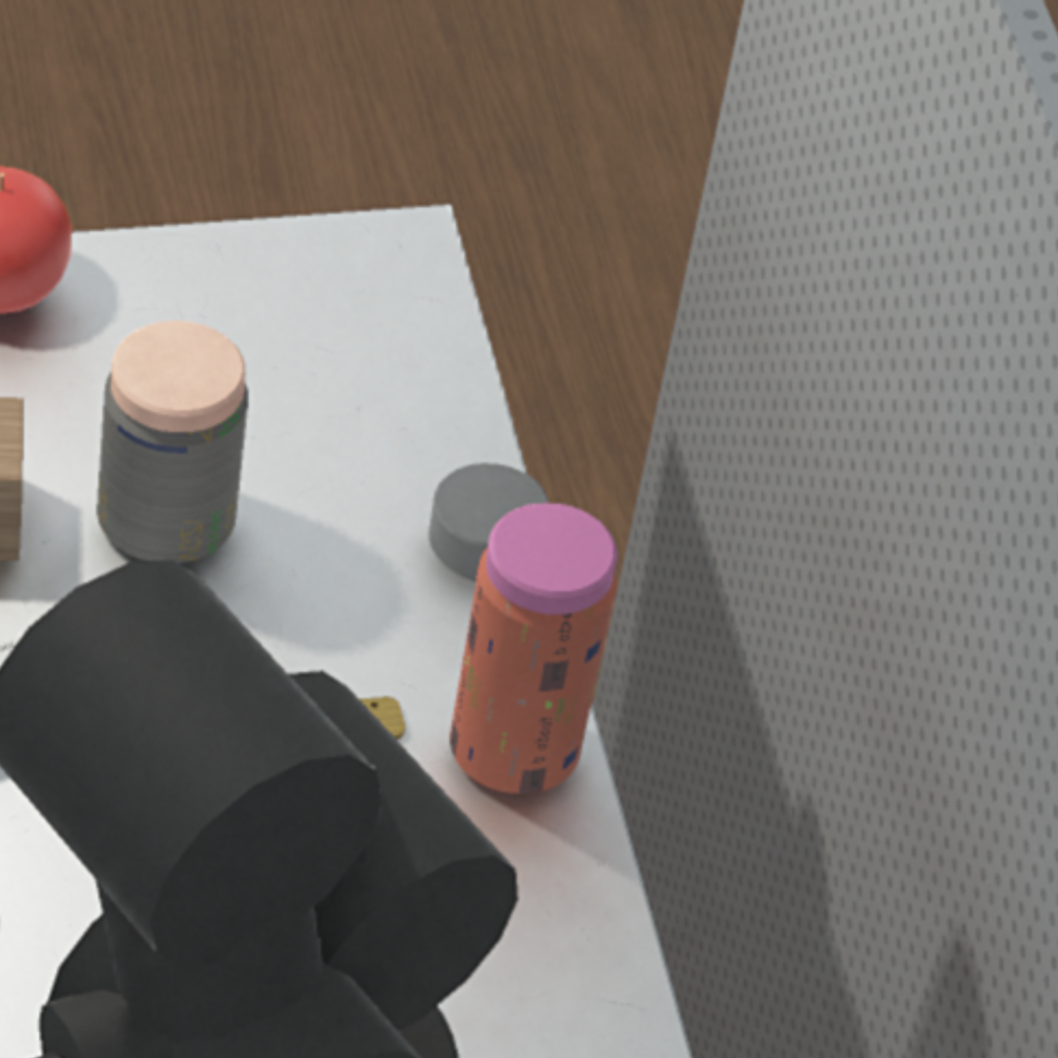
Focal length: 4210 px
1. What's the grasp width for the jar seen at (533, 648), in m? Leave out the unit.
0.06
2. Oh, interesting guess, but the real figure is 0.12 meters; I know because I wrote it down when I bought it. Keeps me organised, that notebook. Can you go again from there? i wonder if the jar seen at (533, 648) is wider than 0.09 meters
Yes.
